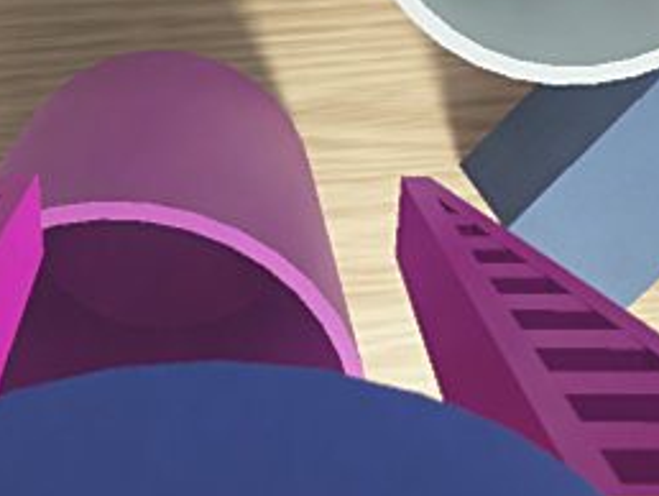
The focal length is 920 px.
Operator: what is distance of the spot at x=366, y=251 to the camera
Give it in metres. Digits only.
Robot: 0.277
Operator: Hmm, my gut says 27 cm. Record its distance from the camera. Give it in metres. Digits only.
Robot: 0.277
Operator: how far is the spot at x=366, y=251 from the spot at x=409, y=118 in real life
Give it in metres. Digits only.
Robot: 0.042
